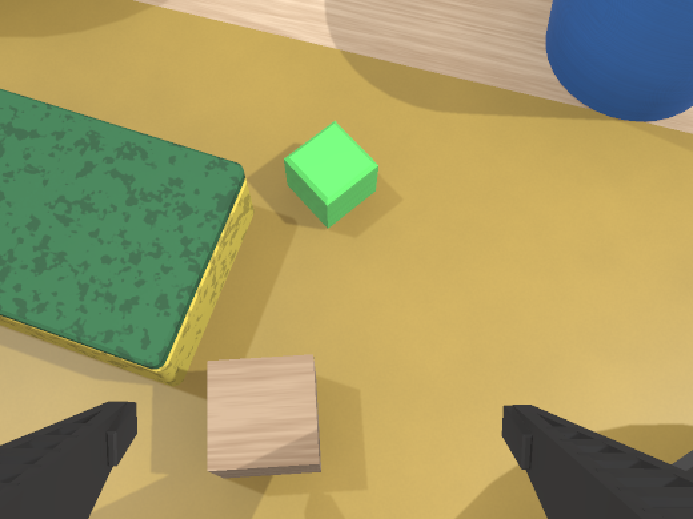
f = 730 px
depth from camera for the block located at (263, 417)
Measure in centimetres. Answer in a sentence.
The depth is 19.5 cm.

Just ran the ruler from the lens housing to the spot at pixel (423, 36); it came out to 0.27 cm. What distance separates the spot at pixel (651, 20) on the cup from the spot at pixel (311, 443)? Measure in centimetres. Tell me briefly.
Looks like 15.1 cm.

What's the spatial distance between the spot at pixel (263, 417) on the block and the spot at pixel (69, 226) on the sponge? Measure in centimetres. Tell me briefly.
About 7.9 cm.

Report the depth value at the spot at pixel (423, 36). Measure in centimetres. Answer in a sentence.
It looks closer to 27.4 cm, so I'd double-check that 0.27 cm.

